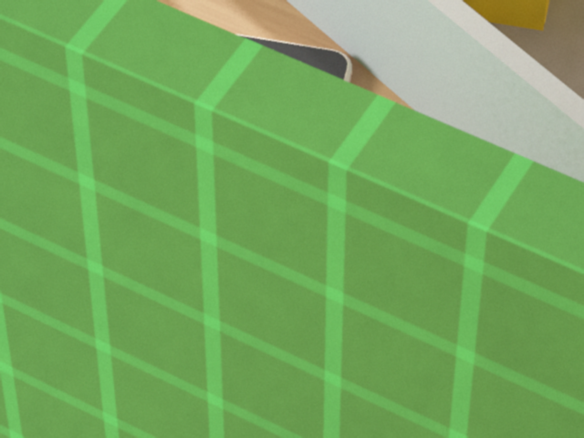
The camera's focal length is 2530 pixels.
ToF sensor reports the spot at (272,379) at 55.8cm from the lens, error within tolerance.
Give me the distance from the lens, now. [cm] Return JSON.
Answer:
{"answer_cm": 55.8}
